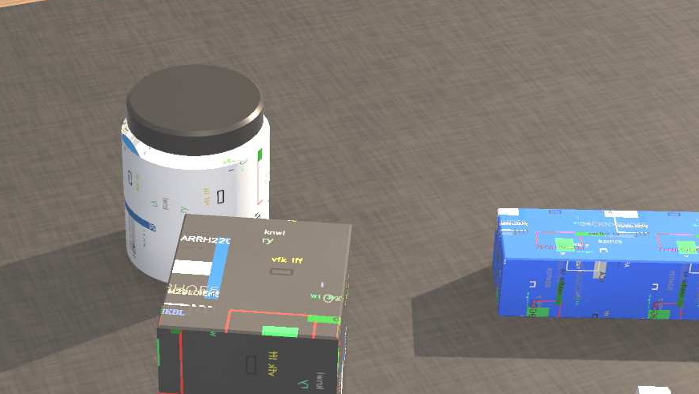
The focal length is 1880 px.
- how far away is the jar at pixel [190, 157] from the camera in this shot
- That's 96.3 cm.
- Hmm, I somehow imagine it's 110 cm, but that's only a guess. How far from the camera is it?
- About 96.3 cm from the camera.
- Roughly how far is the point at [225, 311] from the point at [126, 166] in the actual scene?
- Around 32.5 cm.
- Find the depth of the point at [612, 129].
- Looks like 116 cm.
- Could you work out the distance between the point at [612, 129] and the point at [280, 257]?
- Estimated: 49.7 cm.
